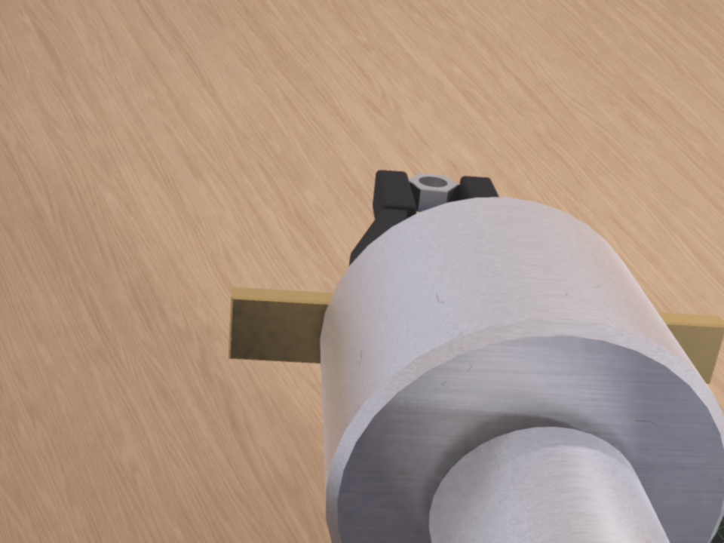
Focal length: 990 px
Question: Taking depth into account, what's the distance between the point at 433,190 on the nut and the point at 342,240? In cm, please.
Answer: ~164 cm

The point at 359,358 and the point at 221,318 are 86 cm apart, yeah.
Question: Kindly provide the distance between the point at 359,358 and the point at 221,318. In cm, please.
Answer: 86 cm

